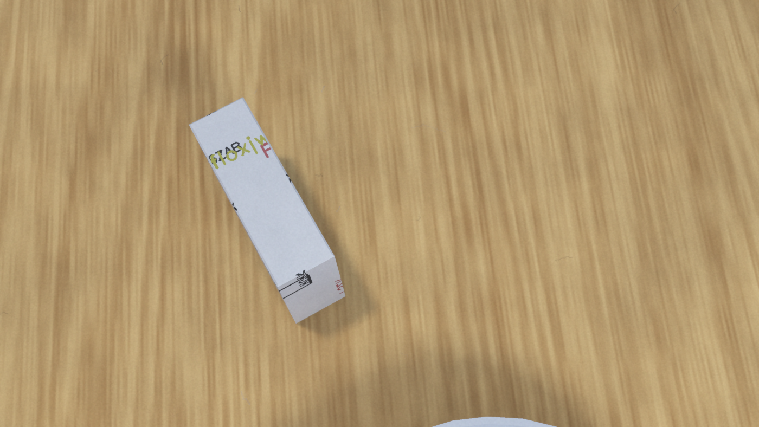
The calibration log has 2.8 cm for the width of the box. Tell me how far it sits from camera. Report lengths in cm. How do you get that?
True size = 2.8 cm (your figure)
Edges: (242, 224), (298, 193)
Apparent size = sqrt((298 - 242)**2 + (224 - 193)**2) = 64 px
Focal length ~ 930 px
Distance = focal length * true size / apparent size = 930 * 2.8 / 64 = 40.7 cm
